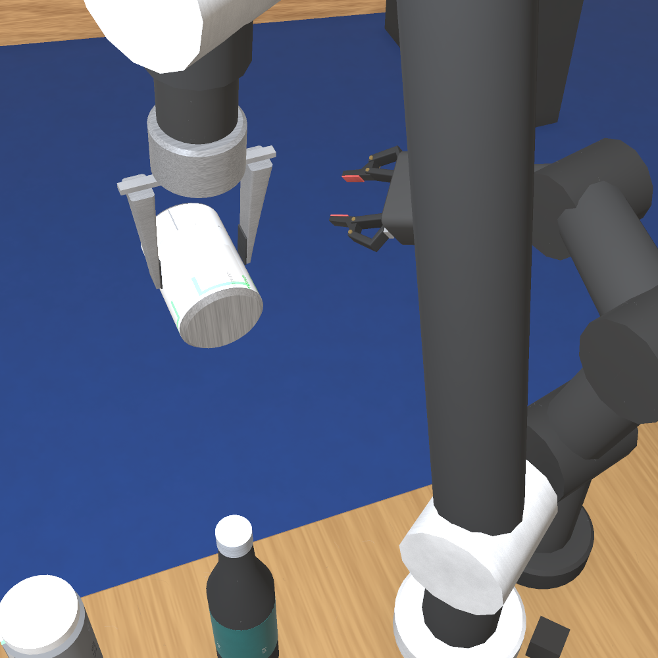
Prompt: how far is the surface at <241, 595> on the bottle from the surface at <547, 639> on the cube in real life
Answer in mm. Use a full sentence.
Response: From the surface at <547, 639> on the cube to the surface at <241, 595> on the bottle it is 315 millimeters.

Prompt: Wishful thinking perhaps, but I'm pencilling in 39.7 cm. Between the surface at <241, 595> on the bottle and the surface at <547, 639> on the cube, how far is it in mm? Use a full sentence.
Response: The vector from the surface at <547, 639> on the cube to the surface at <241, 595> on the bottle has a length of 315 millimeters.

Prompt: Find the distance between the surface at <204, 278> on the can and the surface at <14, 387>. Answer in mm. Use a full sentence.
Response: A straight line from the surface at <204, 278> on the can to the surface at <14, 387> would be 1469 millimeters long.

